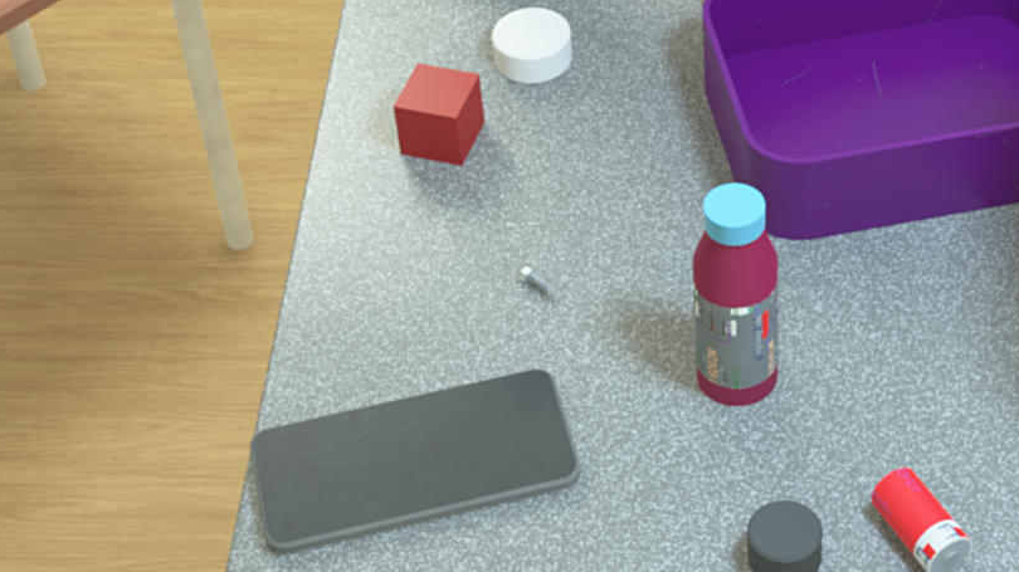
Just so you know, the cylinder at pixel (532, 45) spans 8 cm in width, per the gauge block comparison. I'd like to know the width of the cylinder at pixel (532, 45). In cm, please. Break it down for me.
Real size = 8.0 cm, as given
So the width is 8.0 cm.
